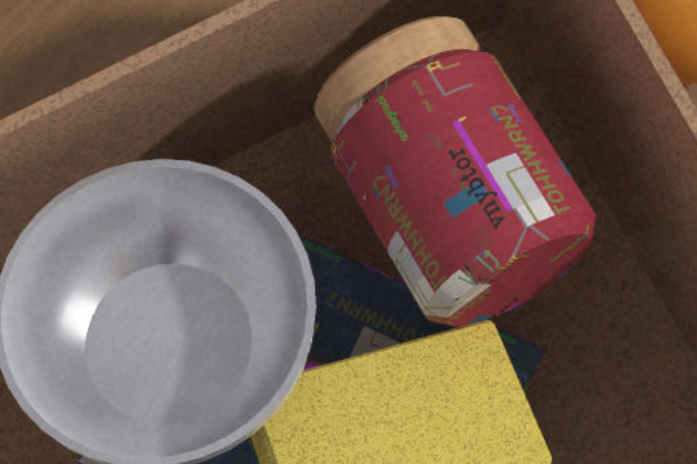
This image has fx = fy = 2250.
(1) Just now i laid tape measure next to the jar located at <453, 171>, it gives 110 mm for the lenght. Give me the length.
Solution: 110 mm
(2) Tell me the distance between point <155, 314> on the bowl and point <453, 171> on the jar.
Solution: 123 mm
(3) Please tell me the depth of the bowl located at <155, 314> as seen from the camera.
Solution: 814 mm
